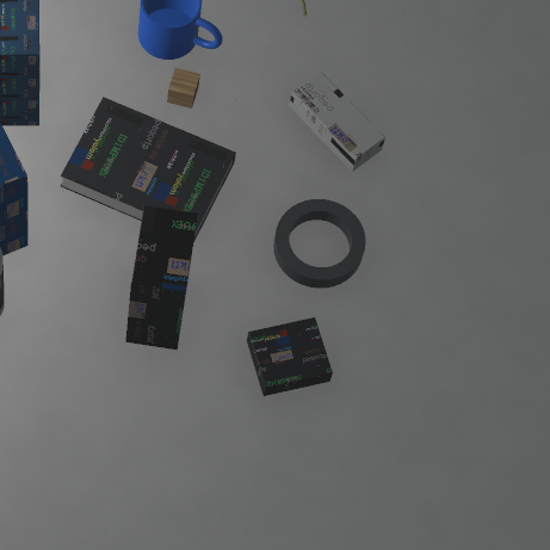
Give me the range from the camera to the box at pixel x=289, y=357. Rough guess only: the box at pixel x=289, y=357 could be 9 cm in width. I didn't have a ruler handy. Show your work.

Physical size ~ 8.5 cm
Edges: (254, 364), (324, 348)
Size in pixels = sqrt((324 - 254)**2 + (364 - 348)**2) = 72 px
Focal length ~ 2220 px
Depth = focal length * physical size / size in pixels = 2220 * 8.5 / 72 = 262.1 cm
